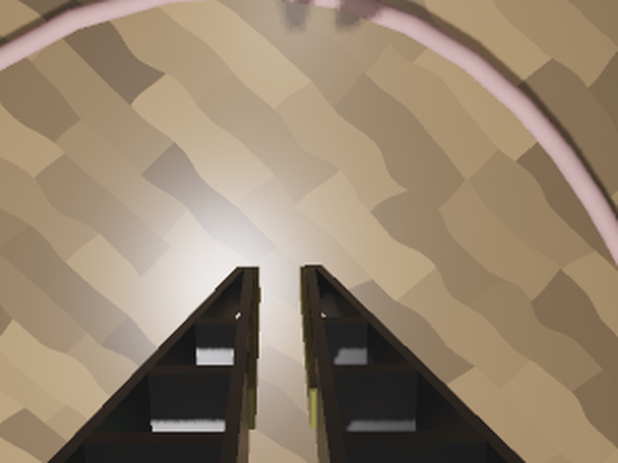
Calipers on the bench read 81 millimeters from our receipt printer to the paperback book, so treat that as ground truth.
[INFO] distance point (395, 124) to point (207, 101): 58 millimeters.
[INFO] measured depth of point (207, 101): 191 millimeters.
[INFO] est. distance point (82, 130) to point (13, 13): 41 millimeters.
